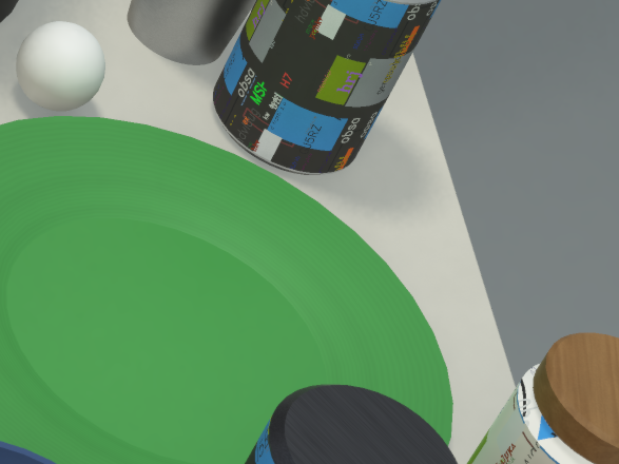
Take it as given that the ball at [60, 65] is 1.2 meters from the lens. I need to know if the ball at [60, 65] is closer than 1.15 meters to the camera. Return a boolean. False
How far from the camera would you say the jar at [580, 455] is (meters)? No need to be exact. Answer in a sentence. The depth at the jar at [580, 455] is 1.02 meters.
